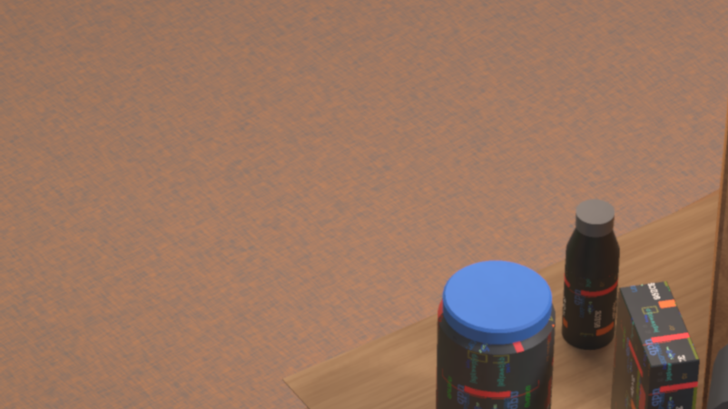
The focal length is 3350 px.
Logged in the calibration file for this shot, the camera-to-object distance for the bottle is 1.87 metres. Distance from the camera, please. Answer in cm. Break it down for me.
Depth ≈ 187.0 cm (as stated)
No estimate is needed, so the answer is 187.0 cm.
